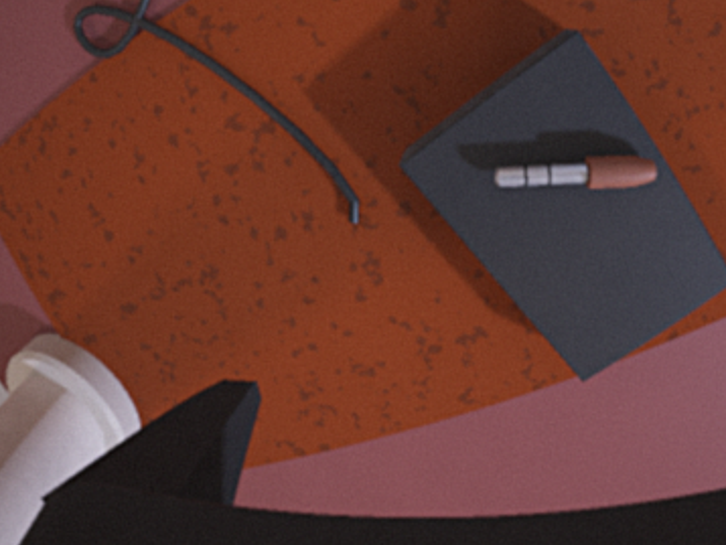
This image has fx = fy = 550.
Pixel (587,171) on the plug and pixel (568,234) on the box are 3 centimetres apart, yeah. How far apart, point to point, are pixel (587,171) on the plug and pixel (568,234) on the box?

3 centimetres

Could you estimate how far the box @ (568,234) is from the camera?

~20.2 centimetres

